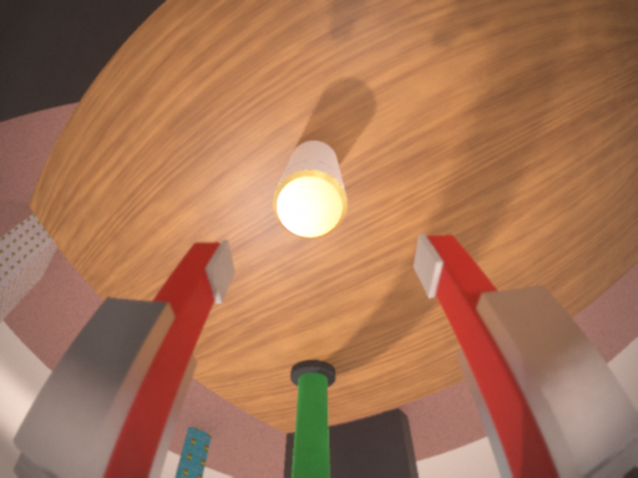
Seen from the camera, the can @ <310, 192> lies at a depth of 18cm.
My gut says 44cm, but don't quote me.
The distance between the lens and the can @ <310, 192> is 18cm.
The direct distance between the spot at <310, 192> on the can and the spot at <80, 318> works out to 233cm.
